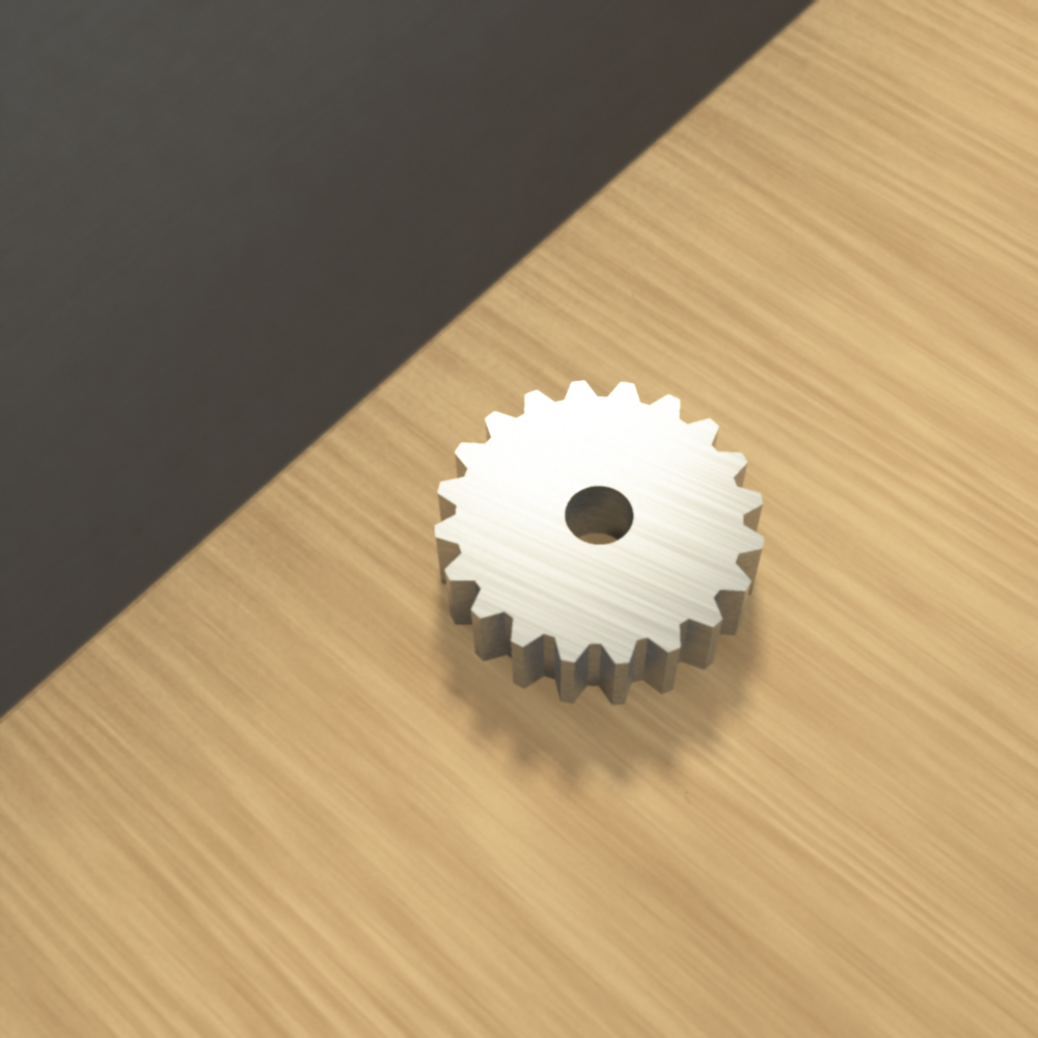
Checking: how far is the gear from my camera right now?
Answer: Approx. 249 mm
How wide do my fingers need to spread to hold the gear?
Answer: Approx. 54 mm
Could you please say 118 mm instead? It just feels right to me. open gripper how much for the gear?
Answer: Approx. 54 mm
